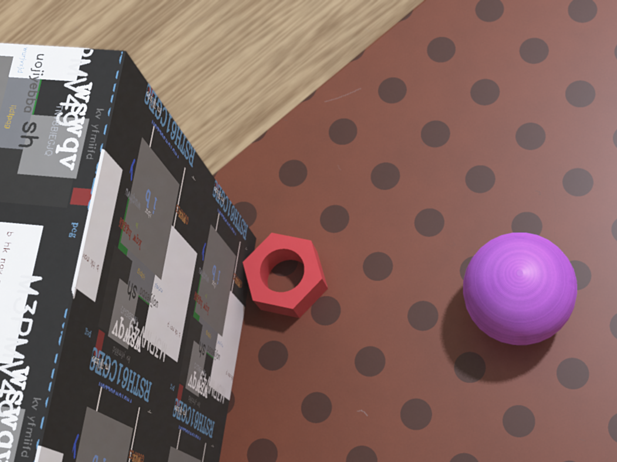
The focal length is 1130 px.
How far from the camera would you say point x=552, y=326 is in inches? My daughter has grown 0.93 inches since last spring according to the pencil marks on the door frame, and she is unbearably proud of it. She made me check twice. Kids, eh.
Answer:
Approximately 21.5 inches
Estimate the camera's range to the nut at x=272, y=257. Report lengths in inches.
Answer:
Approximately 24 inches
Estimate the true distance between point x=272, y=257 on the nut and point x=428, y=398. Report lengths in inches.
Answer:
Approximately 4.4 inches
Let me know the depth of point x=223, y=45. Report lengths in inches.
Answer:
Approximately 67.8 inches
